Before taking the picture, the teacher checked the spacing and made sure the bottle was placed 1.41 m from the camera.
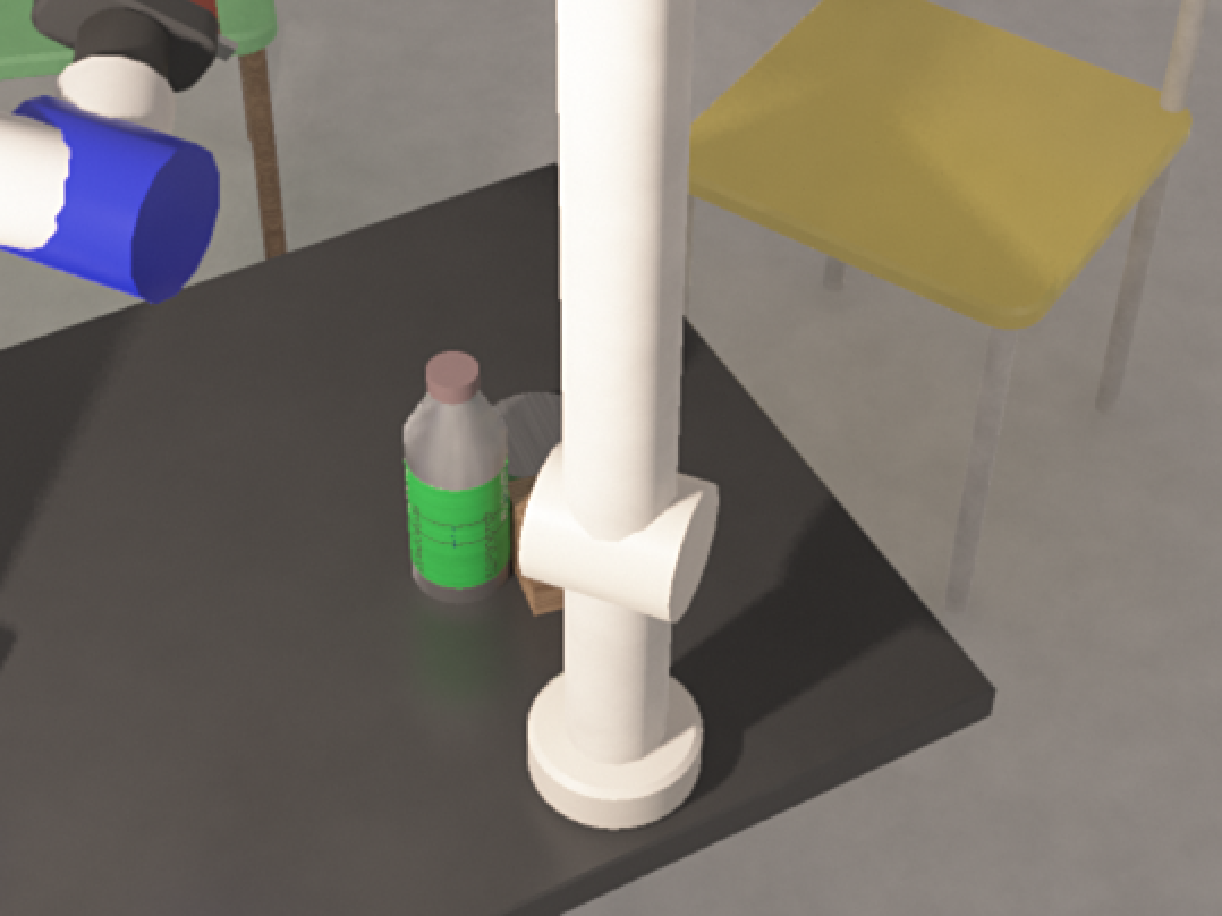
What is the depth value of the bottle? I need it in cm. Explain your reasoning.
Distance = 141.0 cm (as stated)
So the depth is 141.0 cm.
